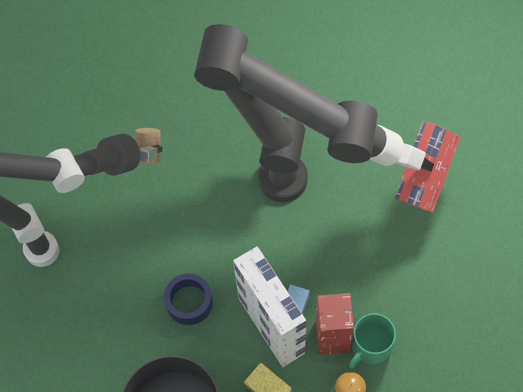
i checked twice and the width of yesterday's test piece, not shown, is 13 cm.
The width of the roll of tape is 10 cm.
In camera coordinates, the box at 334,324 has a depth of 209 cm.
